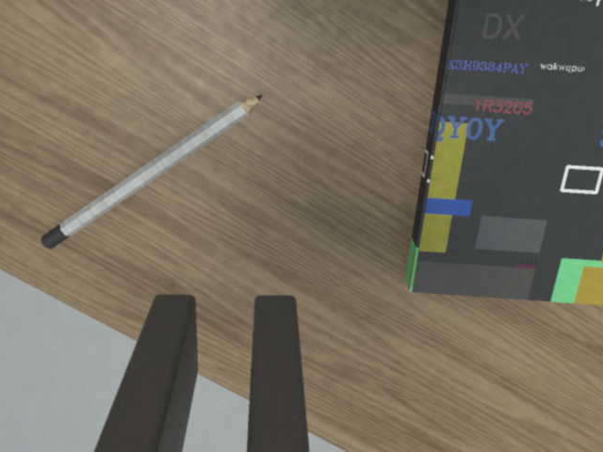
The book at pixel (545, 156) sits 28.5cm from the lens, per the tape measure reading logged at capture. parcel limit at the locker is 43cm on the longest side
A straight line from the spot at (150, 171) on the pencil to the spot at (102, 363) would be 126.5cm long.
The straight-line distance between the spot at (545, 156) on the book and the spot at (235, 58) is 15.1cm.
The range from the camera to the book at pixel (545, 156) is 28.5cm.
